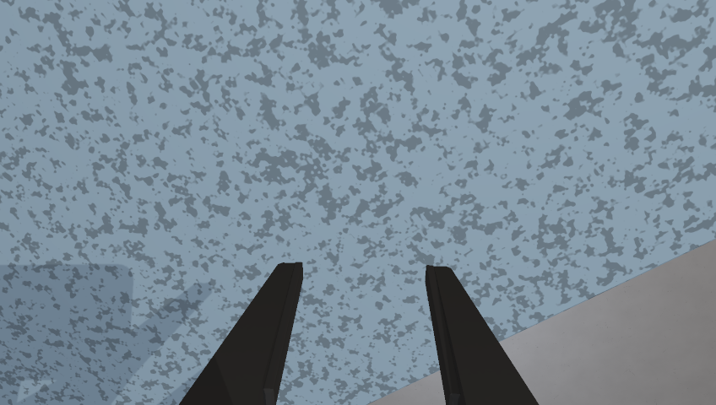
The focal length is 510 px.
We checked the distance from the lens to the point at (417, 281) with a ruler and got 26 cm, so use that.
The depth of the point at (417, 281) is 26 cm.
